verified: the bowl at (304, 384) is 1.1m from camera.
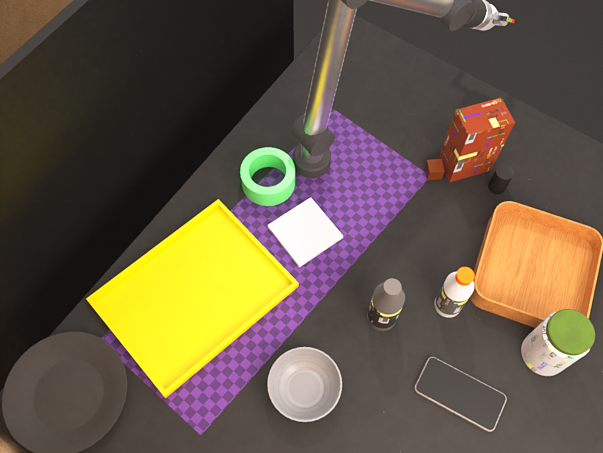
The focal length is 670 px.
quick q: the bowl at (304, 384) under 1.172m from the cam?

yes

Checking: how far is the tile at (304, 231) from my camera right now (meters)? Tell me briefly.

1.216m.

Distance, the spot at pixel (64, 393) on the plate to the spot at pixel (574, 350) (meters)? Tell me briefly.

Straight line: 0.805m.

